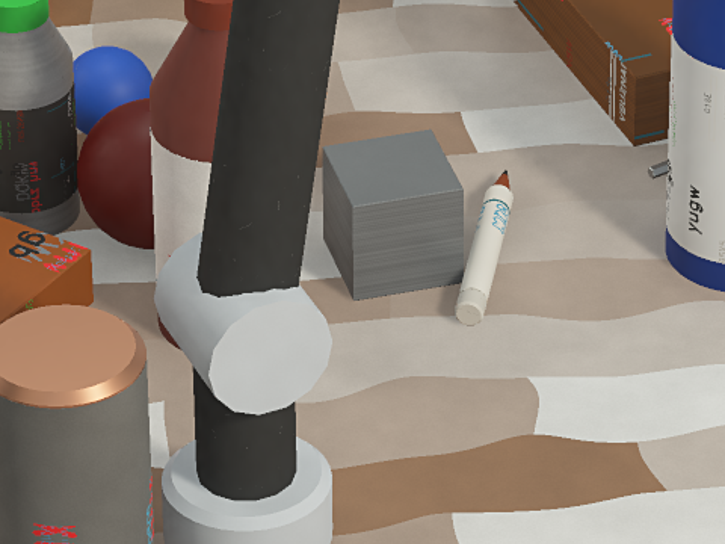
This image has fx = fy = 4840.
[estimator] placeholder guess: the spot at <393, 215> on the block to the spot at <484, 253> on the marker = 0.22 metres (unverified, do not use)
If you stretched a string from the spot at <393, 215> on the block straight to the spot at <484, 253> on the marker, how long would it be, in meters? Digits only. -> 0.05
